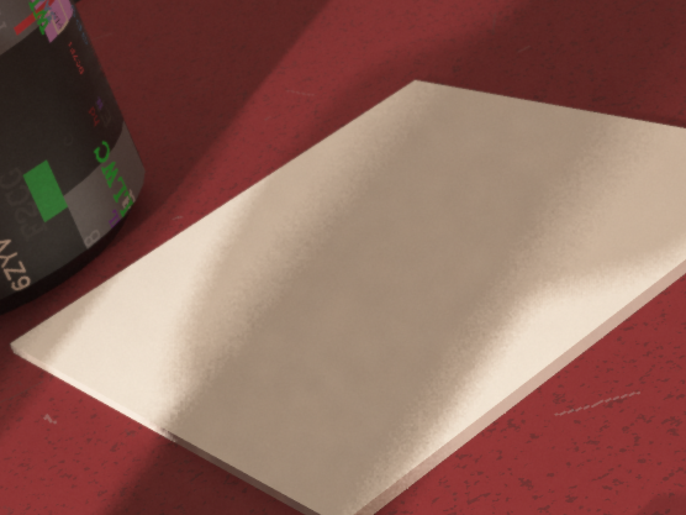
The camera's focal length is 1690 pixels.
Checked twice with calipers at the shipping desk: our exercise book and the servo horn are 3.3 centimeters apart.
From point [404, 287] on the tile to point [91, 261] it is 8.5 centimeters.
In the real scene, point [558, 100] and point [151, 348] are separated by 10 centimeters, point to point.
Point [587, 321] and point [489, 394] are 2.1 centimeters apart.
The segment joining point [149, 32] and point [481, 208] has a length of 18.6 centimeters.
